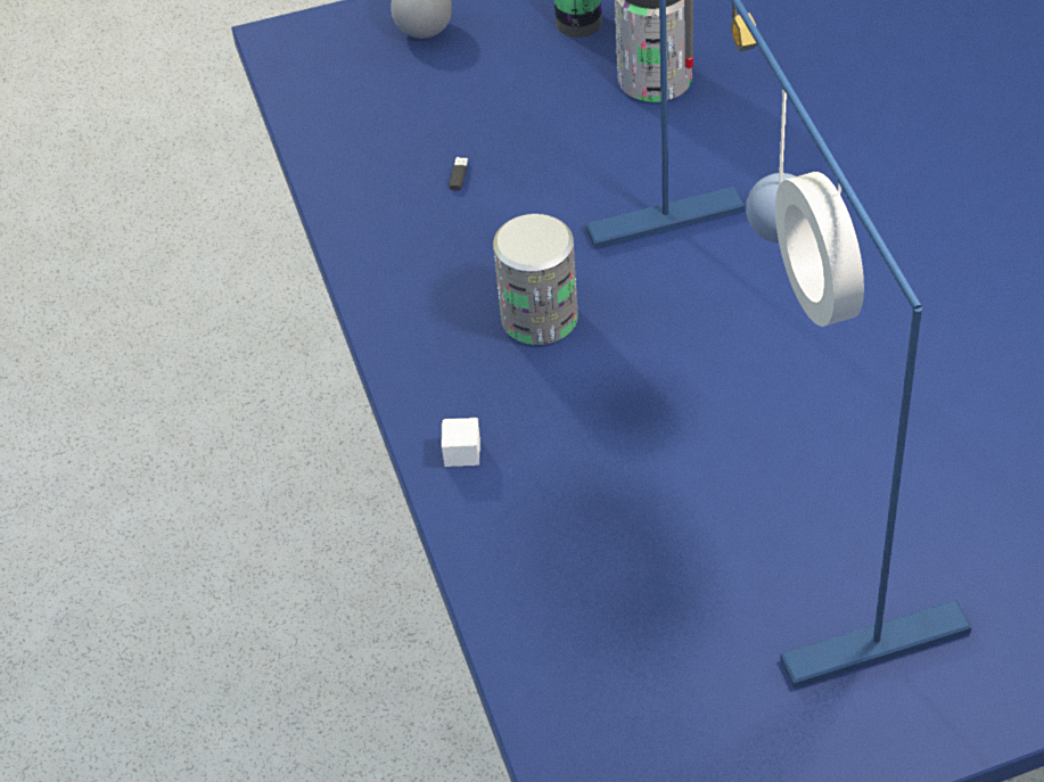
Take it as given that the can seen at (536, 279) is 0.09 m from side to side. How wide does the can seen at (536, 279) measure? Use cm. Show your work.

Physical size = 9.0 cm (given)
No estimate is needed, so the answer is 9.0 cm.
